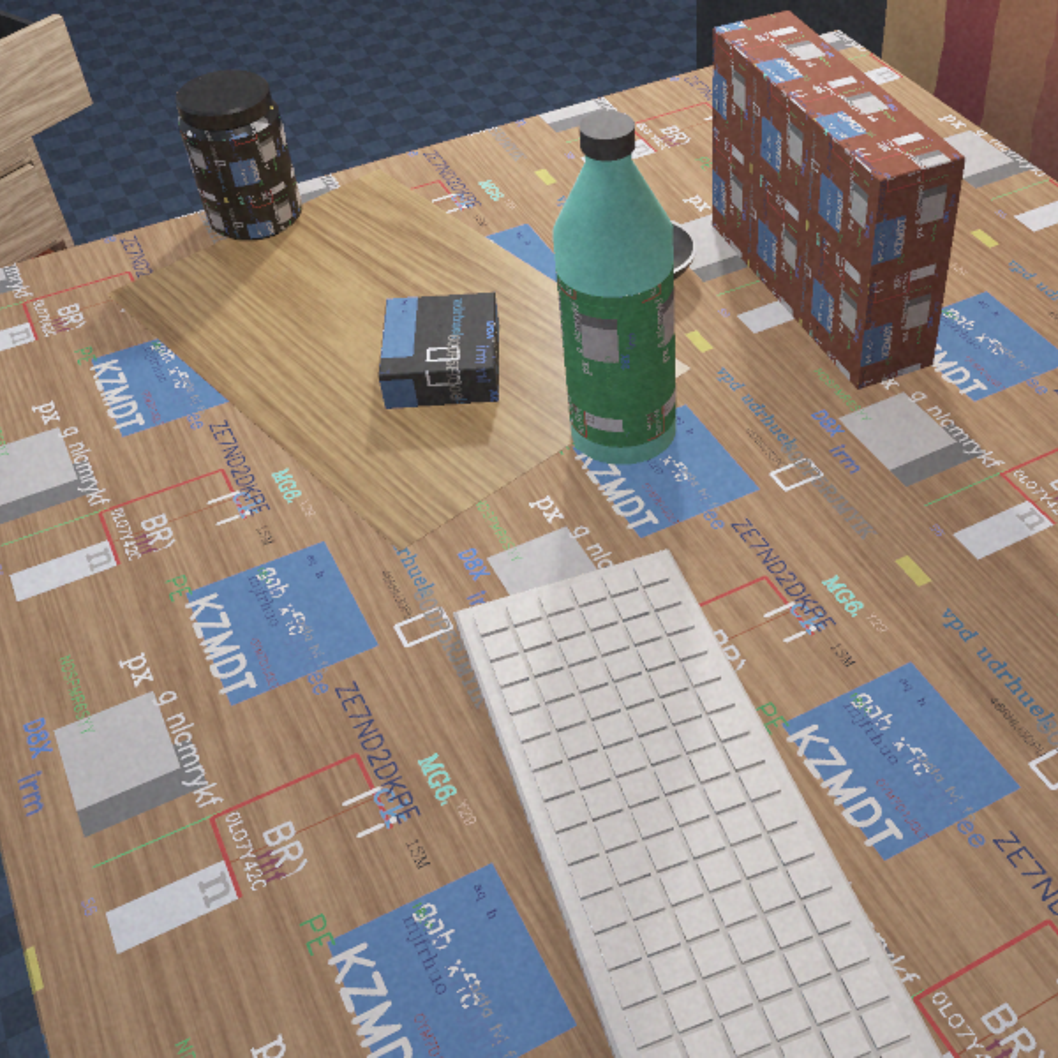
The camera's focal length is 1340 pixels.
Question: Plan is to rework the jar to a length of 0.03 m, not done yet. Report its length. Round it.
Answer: approx. 0.12 m

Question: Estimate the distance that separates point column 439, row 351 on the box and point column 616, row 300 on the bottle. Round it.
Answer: approx. 0.18 m

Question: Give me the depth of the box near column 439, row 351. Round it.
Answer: approx. 0.89 m

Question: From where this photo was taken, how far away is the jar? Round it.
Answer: approx. 0.98 m

